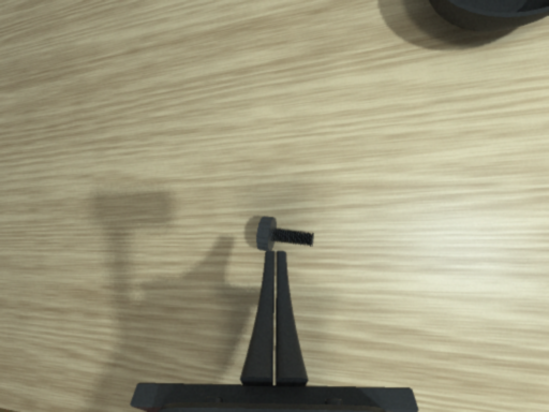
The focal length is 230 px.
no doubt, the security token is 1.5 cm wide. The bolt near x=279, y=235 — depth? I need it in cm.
I'd say 18.9 cm.
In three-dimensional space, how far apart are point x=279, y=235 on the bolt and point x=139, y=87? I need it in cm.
That's roughly 22.9 cm.
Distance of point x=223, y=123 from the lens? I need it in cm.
23.1 cm, roughly.
